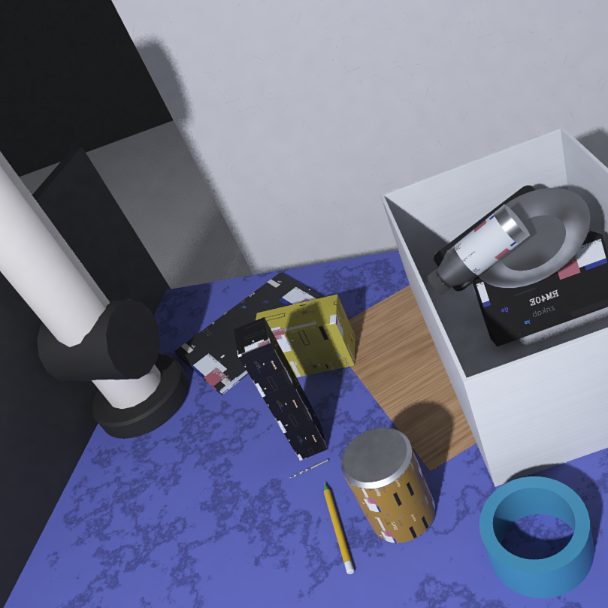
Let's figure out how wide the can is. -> 71 millimetres
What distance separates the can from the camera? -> 652 millimetres
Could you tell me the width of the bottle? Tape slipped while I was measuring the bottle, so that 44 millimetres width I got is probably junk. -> 46 millimetres
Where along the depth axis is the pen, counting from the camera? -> 747 millimetres
